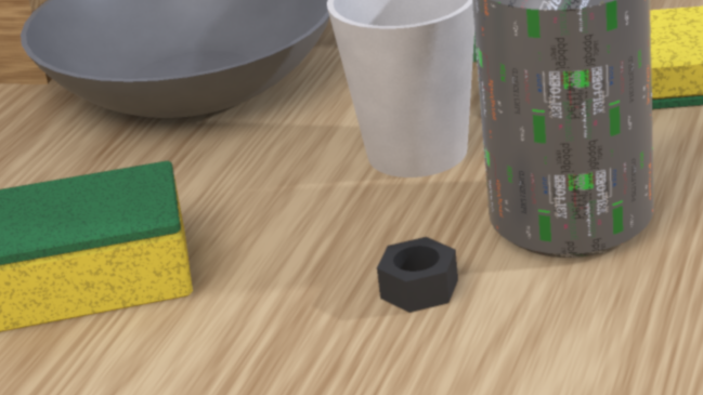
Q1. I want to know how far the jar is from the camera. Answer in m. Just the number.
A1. 0.658

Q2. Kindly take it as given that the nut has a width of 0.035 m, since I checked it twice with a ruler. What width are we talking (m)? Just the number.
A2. 0.035

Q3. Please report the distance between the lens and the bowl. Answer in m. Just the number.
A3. 0.943

